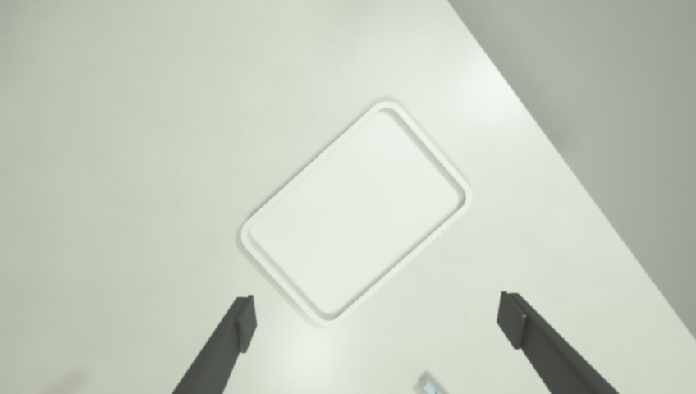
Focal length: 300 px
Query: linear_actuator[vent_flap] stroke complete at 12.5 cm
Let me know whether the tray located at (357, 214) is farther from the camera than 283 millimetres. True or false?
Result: true
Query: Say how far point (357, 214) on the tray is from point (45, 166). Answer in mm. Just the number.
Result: 363
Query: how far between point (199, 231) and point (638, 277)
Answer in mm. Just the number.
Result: 531
